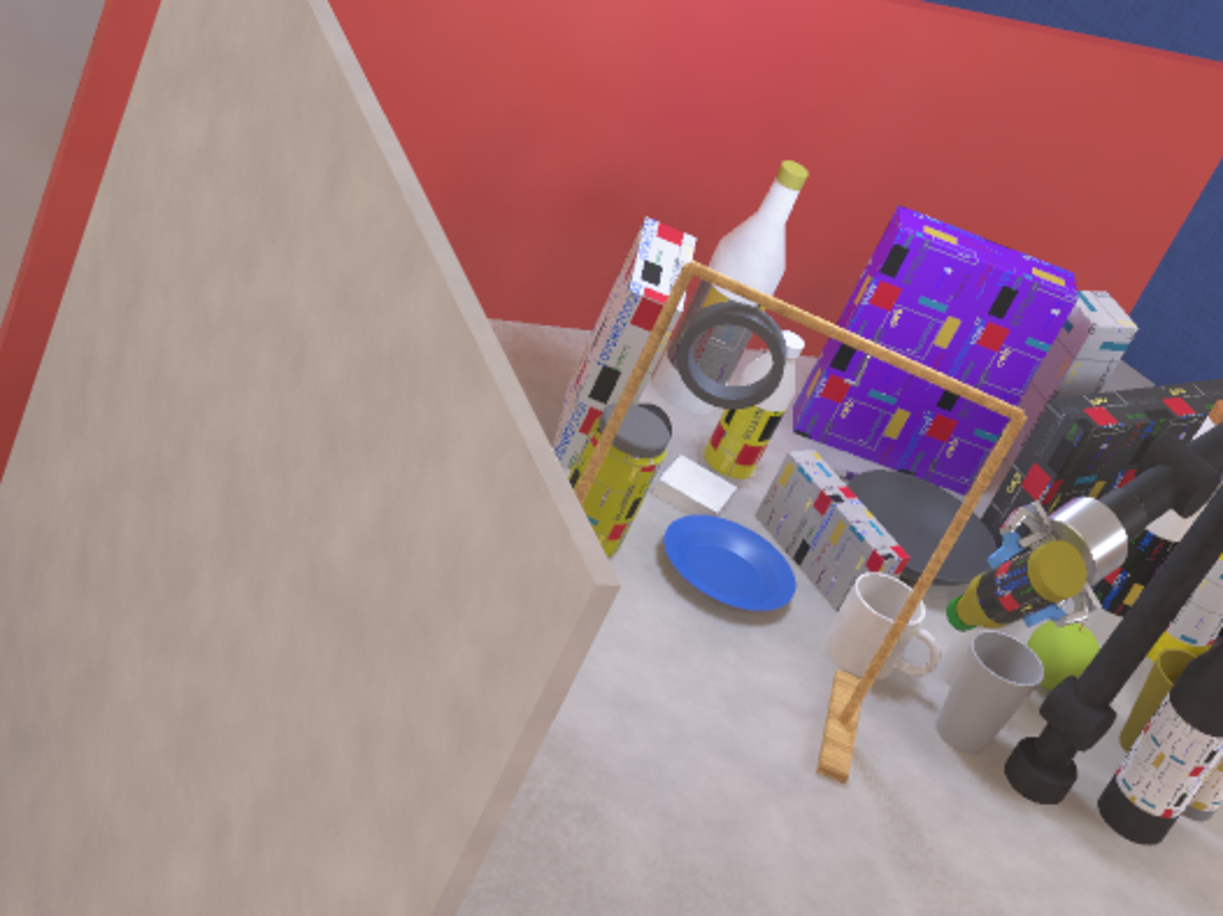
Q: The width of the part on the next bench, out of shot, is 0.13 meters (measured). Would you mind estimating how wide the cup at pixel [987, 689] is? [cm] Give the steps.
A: Distance ≈ 276.5 cm
Opposite edges: (958, 670), (1011, 715)
Apparent size = √((1011 - 958)² + (715 - 670)²) = 70 px
Focal length ≈ 2830 px
Physical size = distance × apparent size / focal length = 276.5 × 70 / 2830 = 6.8 cm
